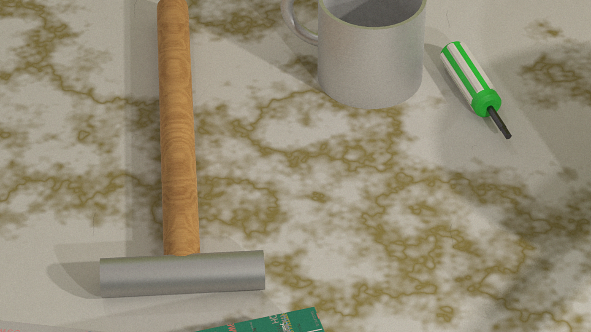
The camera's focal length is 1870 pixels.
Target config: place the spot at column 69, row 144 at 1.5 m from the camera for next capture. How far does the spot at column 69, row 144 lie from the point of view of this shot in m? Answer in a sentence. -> It's roughly 1.4 m from the lens.
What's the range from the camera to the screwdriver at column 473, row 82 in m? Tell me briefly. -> 1.4 m, roughly.
